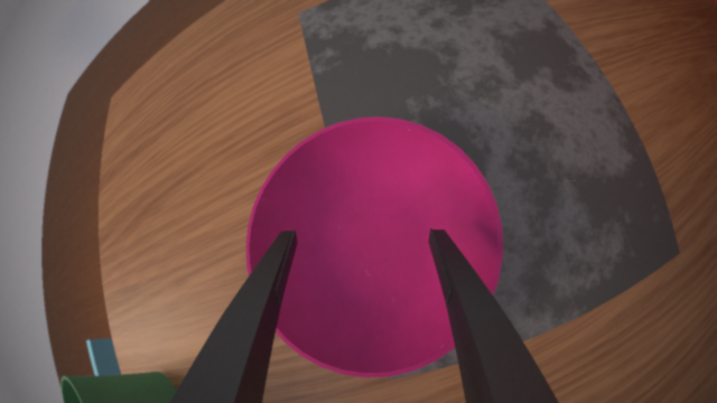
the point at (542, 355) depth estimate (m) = 0.147
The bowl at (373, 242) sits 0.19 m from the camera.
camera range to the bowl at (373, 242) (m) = 0.19
